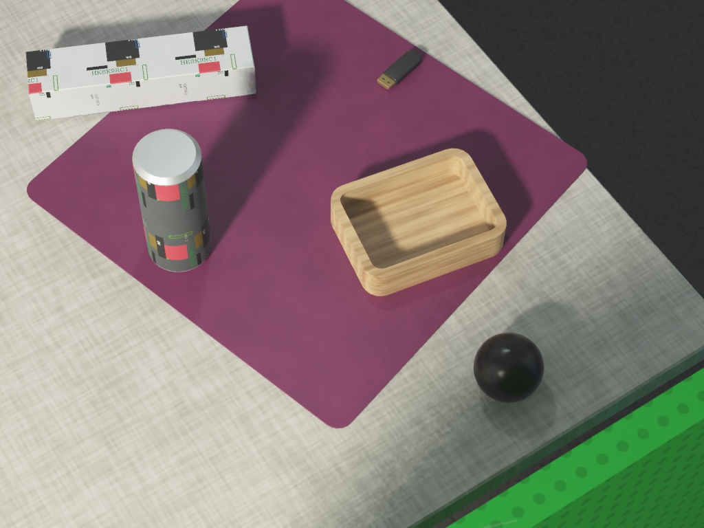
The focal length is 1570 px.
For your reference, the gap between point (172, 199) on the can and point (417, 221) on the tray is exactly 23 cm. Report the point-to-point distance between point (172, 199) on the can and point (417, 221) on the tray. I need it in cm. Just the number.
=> 23
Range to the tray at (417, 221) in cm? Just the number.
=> 134
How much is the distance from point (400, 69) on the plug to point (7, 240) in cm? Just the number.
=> 38
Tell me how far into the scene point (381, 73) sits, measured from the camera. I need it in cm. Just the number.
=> 142
